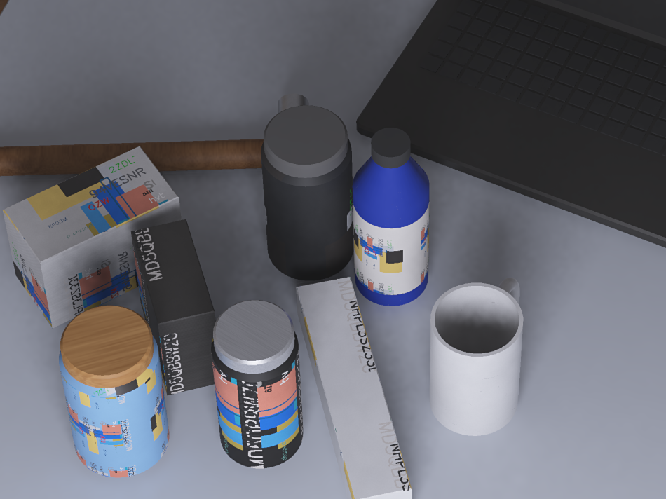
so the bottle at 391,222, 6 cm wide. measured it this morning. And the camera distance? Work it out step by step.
Actual size ≈ 6.0 cm (given)
Edge pixels: (353, 216), (428, 216)
Size in pixels = 428 − 353 = 75 px
Focal length ≈ 2430 px
Distance = focal length × actual size / size in pixels = 2430 × 6.0 / 75 = 194.4 cm
